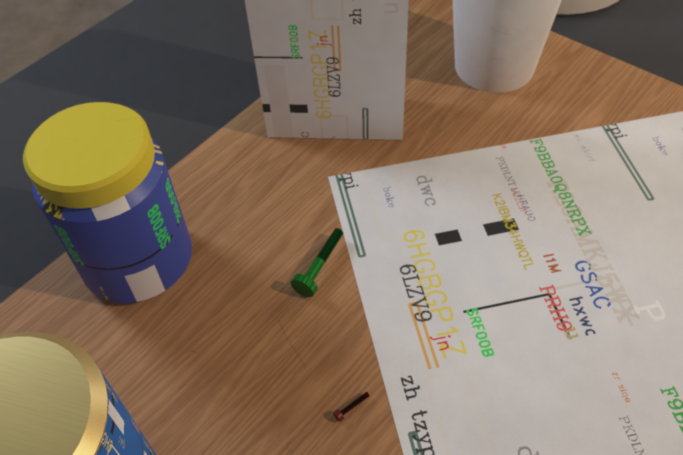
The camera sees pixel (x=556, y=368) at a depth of 35.9 centimetres.
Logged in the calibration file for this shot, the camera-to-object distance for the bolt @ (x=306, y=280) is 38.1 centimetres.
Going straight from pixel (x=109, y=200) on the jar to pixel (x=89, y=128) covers 3.9 centimetres.
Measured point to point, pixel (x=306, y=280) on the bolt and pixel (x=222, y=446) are 9.3 centimetres apart.
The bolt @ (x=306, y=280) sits 38.1 centimetres from the camera.
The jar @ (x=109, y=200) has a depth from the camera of 32.7 centimetres.
